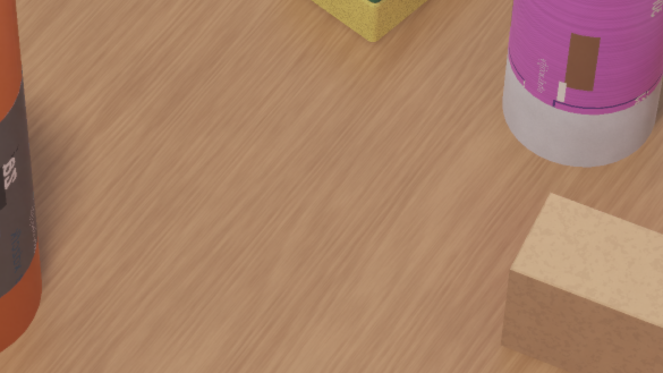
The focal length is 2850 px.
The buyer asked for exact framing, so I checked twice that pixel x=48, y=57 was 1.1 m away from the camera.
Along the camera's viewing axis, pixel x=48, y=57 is 1.1 m out.
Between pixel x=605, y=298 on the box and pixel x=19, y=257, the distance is 0.2 m.
